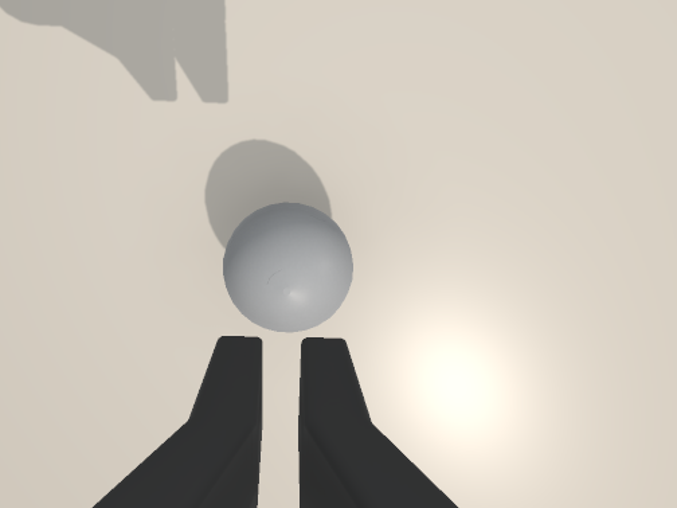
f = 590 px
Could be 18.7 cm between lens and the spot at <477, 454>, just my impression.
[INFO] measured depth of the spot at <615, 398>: 22.5 cm
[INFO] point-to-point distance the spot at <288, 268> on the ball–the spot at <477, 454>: 12.1 cm
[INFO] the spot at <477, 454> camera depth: 22.9 cm
